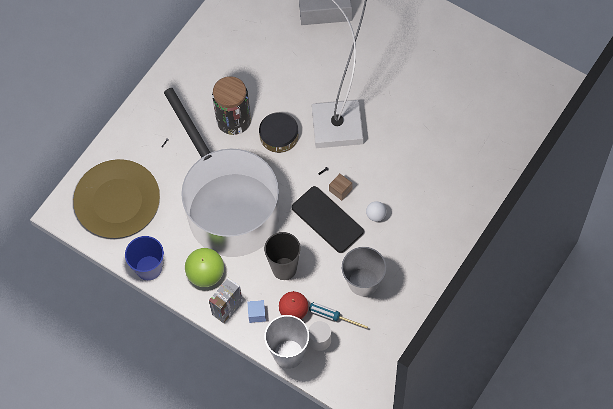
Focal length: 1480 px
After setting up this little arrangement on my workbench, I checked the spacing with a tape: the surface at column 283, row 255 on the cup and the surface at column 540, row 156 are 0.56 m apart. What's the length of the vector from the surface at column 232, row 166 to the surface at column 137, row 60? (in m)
0.95 m
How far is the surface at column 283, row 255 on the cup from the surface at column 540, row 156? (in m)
0.56 m
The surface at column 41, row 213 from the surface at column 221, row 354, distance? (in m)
0.7 m
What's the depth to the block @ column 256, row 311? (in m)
2.37 m
